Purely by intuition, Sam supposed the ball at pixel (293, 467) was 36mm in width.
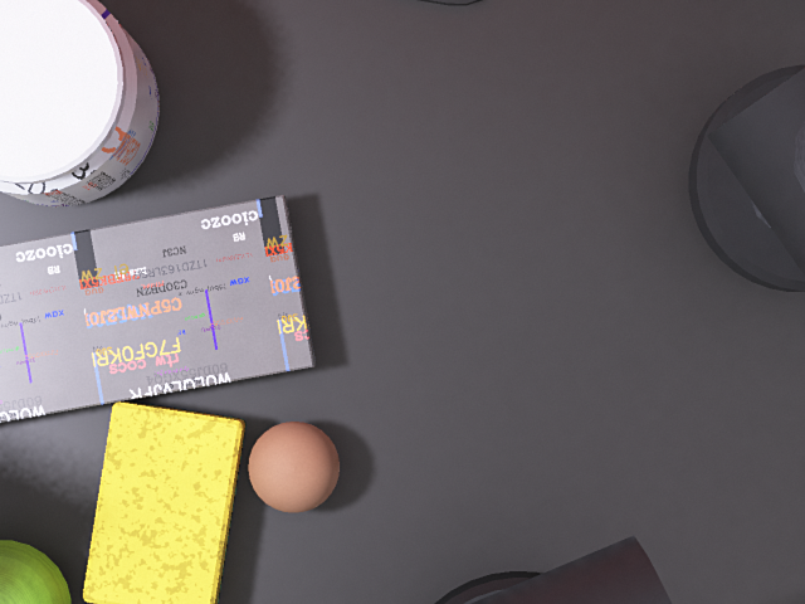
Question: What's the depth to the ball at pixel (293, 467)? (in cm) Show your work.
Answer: Real span ≈ 3.9 cm
Edge pixels: (262, 435), (326, 499)
Apparent span = √((326 - 262)² + (499 - 435)²) = 91 px
Focal length ≈ 2230 px
Distance from the camera = focal length · real span / apparent span = 2230 · 3.9 / 91 = 95.6 cm
